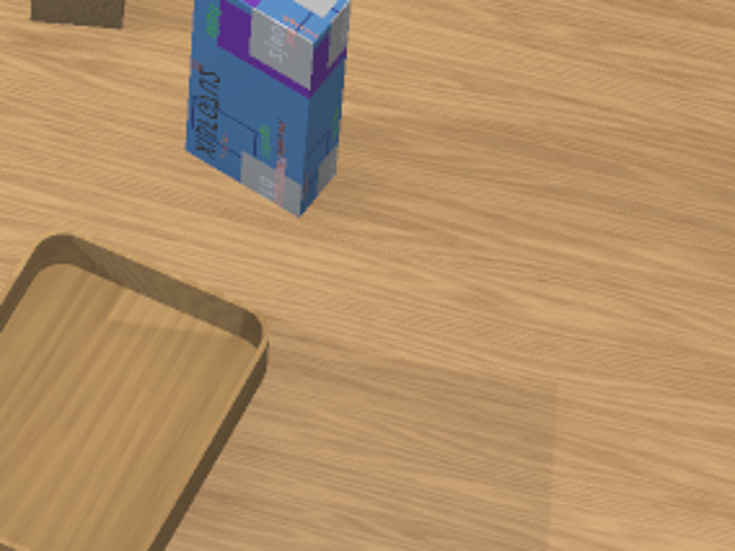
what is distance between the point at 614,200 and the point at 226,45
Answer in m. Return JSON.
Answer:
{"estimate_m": 0.27}
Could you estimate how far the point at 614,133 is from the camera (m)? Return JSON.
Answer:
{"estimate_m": 4.57}
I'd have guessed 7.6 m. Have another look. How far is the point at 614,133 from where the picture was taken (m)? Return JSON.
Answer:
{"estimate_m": 4.57}
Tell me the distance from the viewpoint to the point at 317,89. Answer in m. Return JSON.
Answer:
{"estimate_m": 4.43}
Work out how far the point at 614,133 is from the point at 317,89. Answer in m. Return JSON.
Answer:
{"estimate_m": 0.23}
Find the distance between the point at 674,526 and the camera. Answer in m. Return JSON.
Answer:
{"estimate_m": 4.43}
